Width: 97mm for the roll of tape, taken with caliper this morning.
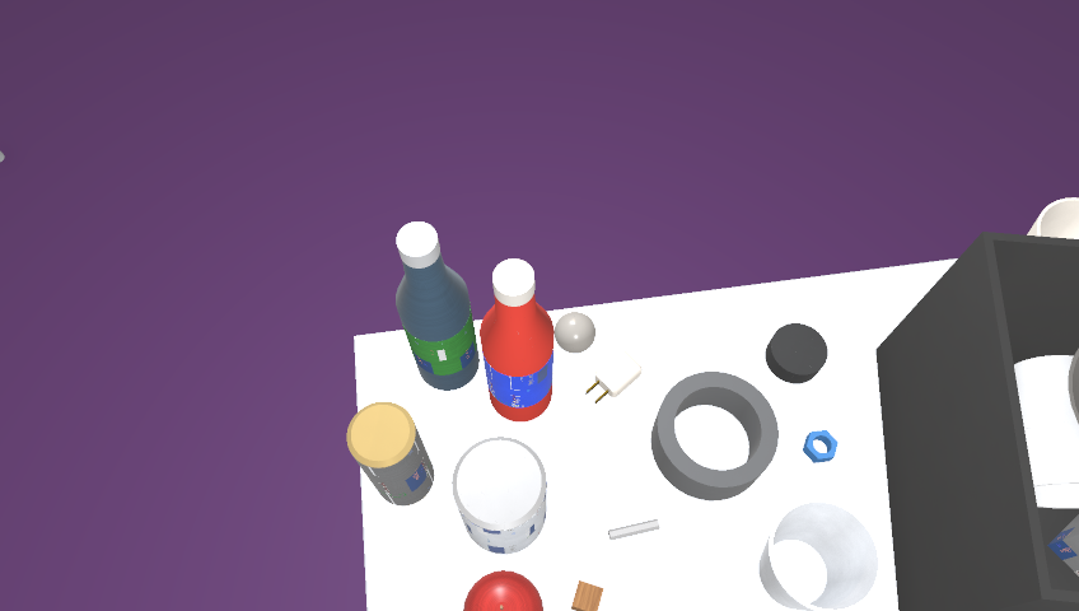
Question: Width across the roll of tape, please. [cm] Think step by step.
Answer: True span = 9.7 cm (from the question)
No estimate is needed, so the answer is 9.7 cm.
